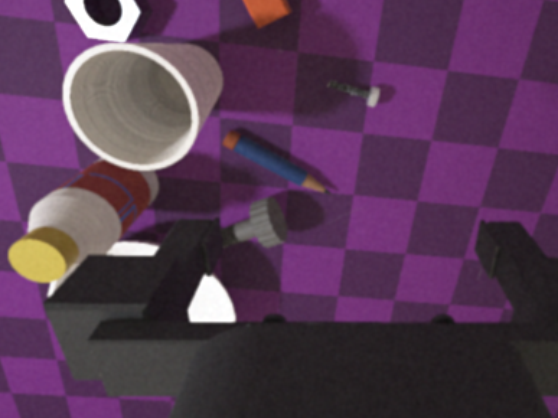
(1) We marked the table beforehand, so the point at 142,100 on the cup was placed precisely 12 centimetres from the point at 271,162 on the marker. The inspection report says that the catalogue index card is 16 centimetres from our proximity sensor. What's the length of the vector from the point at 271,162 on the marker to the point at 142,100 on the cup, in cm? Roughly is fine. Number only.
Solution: 12
